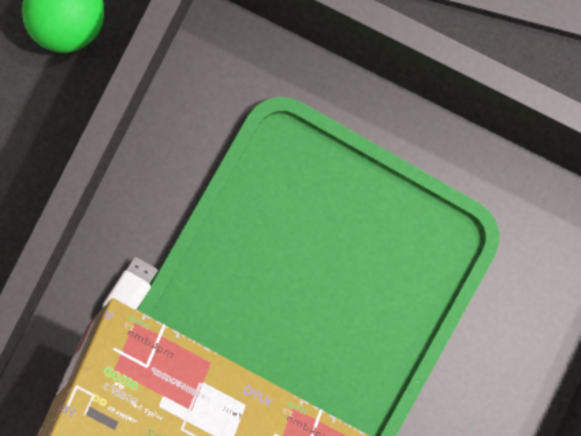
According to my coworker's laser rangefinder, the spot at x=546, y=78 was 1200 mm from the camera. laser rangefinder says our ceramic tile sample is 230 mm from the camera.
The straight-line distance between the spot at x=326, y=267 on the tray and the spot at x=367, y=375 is 76 mm.
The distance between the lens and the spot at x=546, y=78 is 1200 mm.
